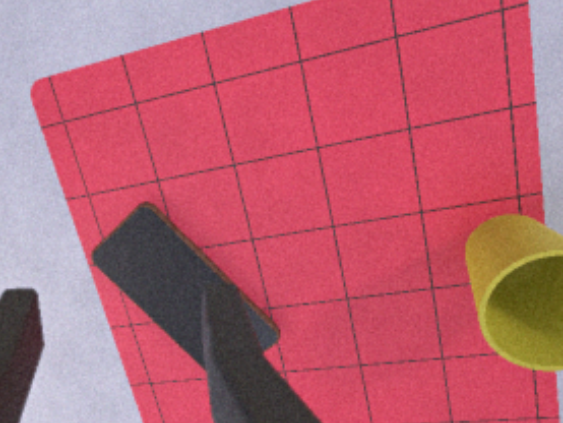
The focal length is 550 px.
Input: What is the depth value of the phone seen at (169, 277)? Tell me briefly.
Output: Roughly 41.6 centimeters from the viewpoint.
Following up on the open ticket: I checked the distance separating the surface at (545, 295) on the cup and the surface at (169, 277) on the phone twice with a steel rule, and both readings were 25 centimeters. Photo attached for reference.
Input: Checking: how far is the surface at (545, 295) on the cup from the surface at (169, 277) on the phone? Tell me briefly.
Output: 25 centimeters
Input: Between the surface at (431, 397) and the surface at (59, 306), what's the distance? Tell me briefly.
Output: Straight line: 30.4 centimeters.
